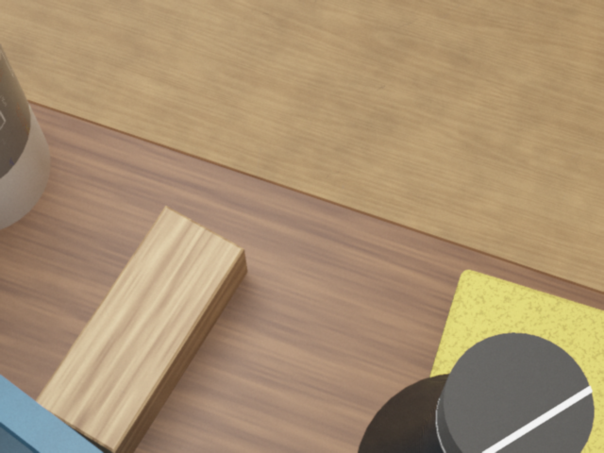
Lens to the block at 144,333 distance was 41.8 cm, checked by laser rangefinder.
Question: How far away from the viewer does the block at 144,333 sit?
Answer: 41.8 cm.

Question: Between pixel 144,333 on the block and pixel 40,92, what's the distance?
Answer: 70.8 cm.

